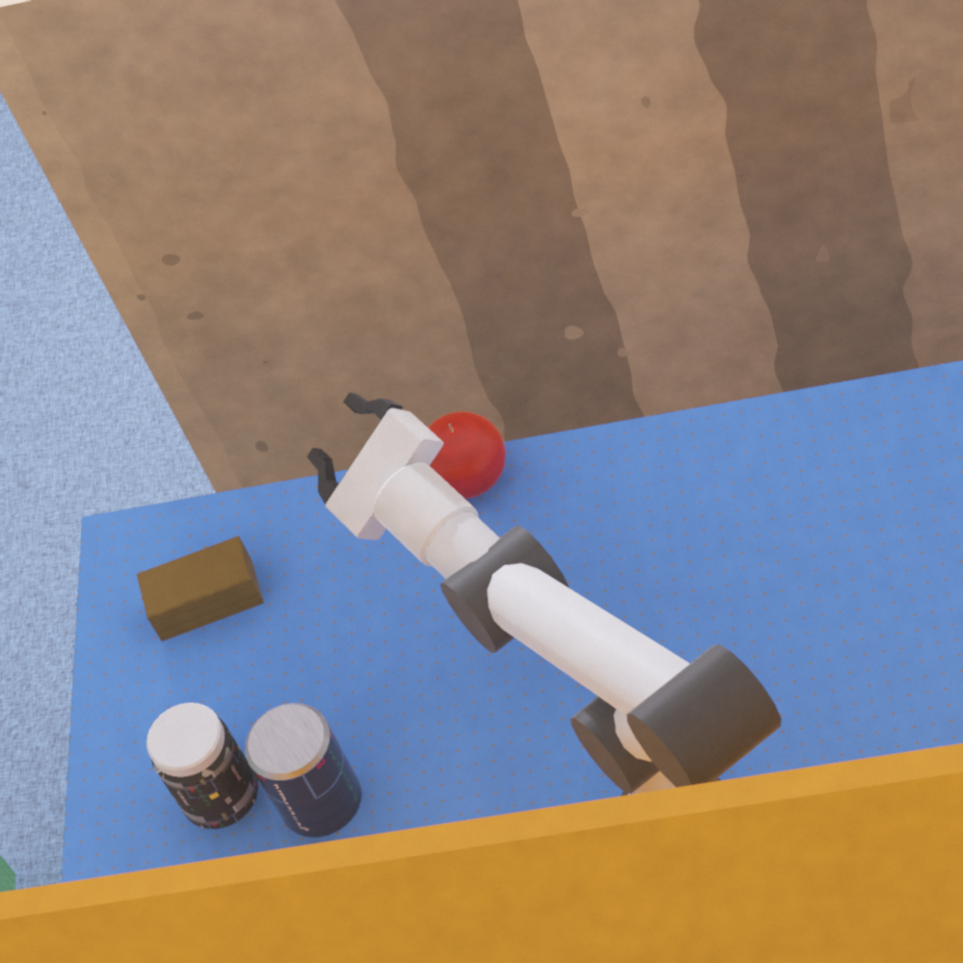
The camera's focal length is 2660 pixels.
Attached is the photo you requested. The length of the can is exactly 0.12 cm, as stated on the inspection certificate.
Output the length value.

That 0.12 cm doesn't fit this picture. I'd estimate 0.12m.

